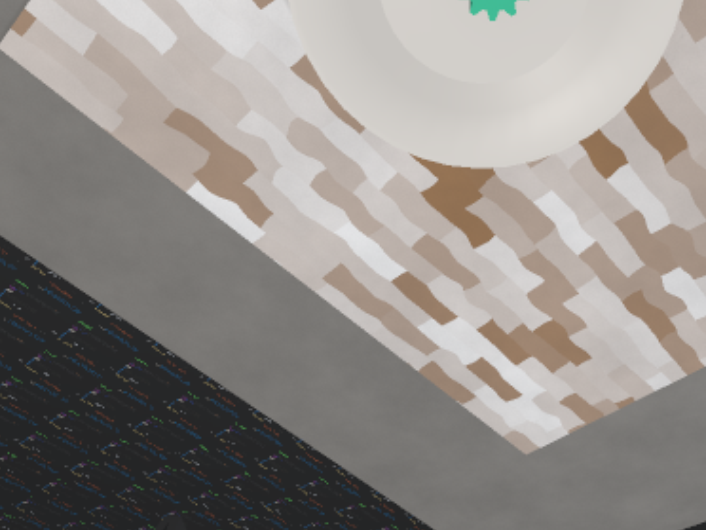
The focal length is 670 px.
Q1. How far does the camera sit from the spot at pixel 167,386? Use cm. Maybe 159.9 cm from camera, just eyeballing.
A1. 172.7 cm.

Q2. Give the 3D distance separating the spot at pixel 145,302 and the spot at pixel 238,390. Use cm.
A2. 9.4 cm.

